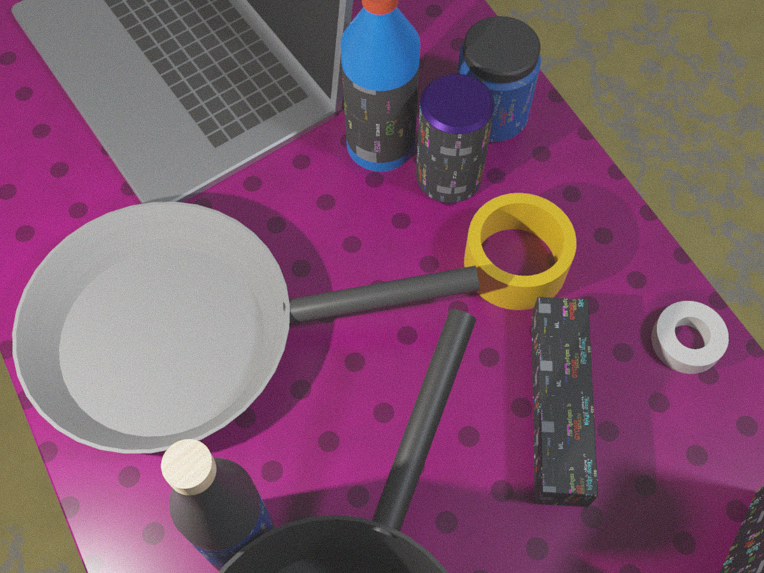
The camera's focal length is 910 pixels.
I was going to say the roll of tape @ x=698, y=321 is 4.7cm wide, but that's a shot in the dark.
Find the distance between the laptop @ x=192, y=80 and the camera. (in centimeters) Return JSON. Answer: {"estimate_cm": 95}
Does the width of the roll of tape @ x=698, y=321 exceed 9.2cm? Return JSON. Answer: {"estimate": false}
